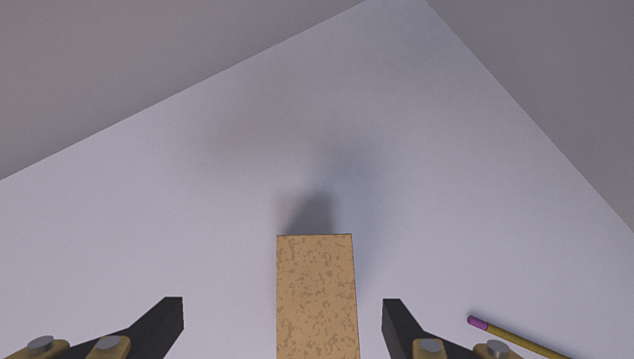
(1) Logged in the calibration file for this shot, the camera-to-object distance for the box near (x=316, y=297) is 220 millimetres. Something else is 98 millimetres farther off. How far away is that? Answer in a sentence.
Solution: That would be 318 millimetres.
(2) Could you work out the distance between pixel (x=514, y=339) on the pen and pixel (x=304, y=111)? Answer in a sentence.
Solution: It comes to 305 millimetres.
